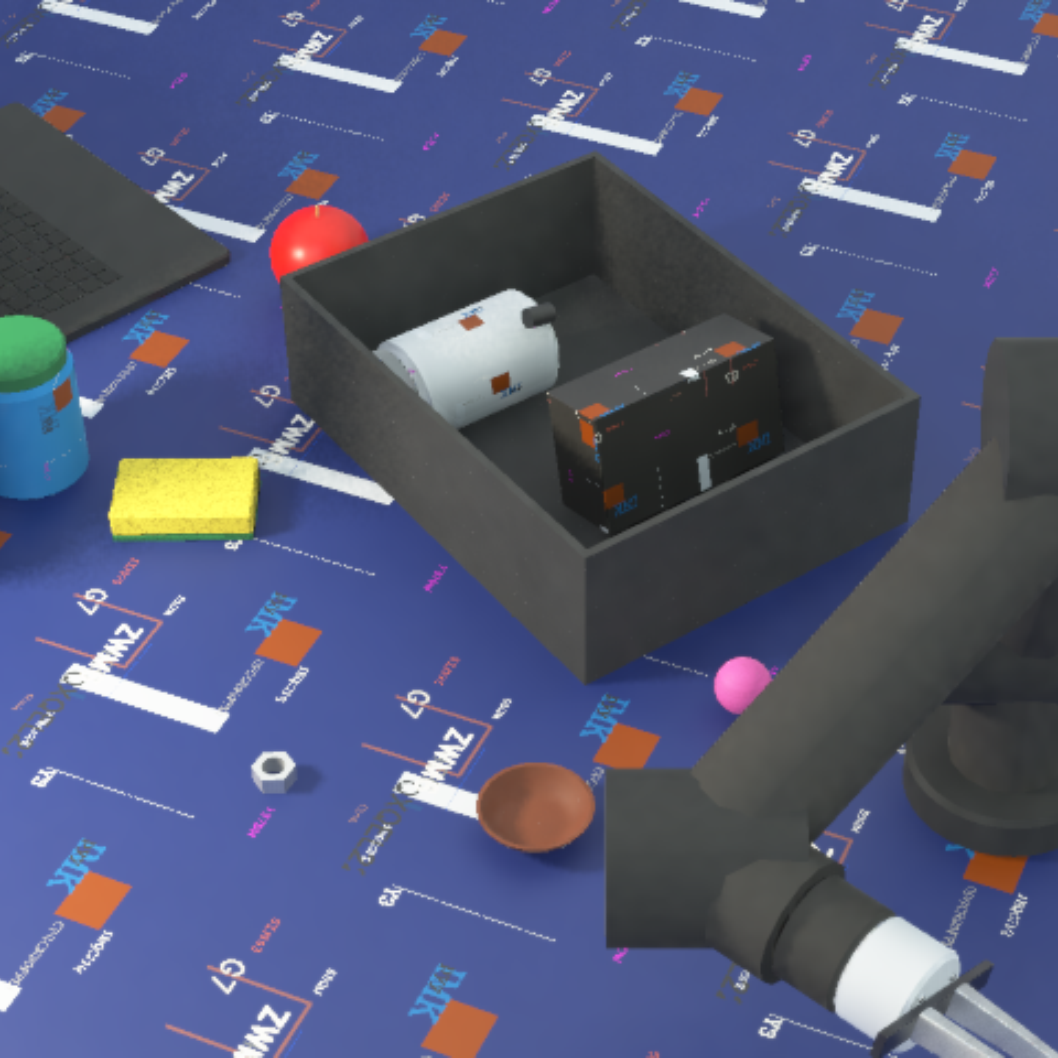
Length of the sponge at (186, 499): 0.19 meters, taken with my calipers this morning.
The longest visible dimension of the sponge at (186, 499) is 0.19 meters.
